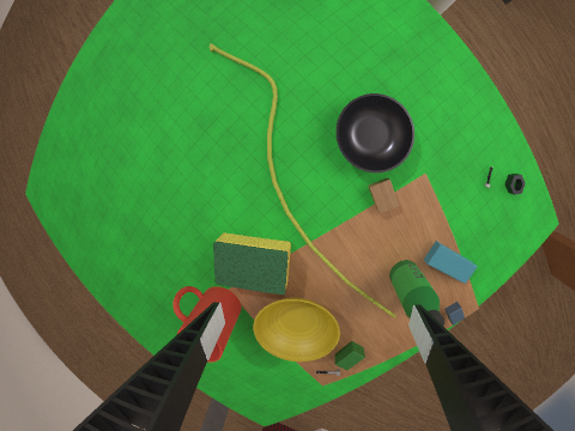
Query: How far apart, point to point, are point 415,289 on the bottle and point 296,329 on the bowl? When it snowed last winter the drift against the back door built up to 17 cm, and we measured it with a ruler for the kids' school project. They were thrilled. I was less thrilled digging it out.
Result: roughly 22.7 cm
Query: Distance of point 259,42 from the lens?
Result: roughly 30.7 cm
